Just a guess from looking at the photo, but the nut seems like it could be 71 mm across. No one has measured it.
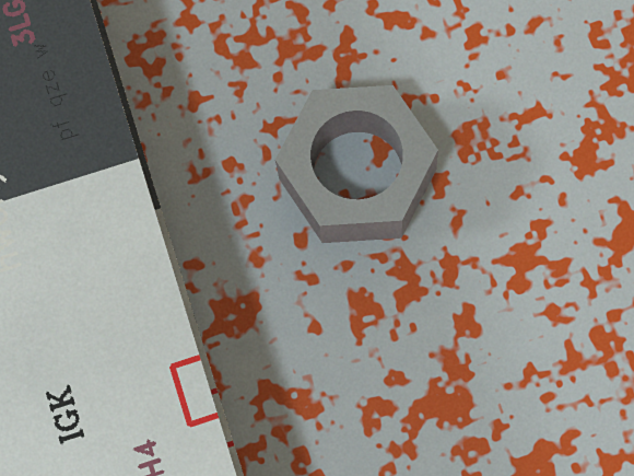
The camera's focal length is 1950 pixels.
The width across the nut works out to 29 mm.
